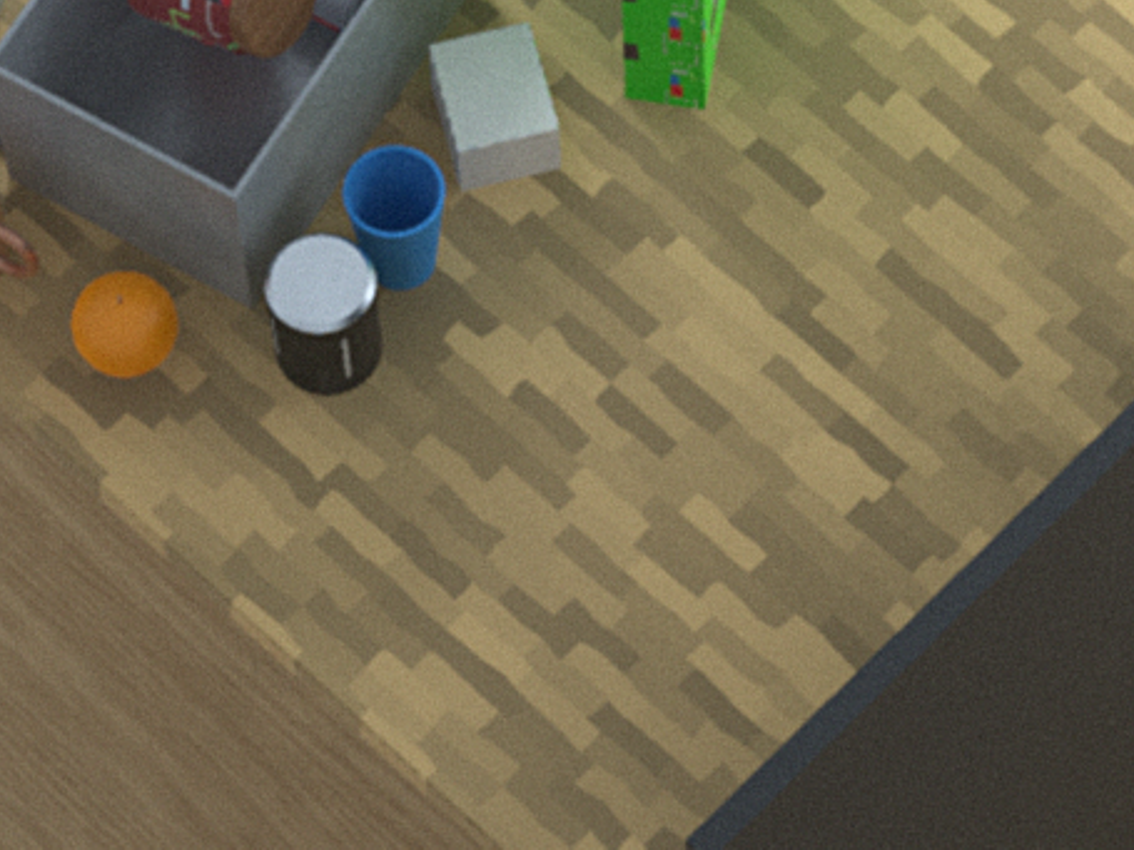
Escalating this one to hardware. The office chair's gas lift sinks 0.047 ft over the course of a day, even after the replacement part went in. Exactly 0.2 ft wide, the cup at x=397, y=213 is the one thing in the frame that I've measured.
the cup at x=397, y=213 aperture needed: 0.2 ft
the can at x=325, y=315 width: 0.2 ft
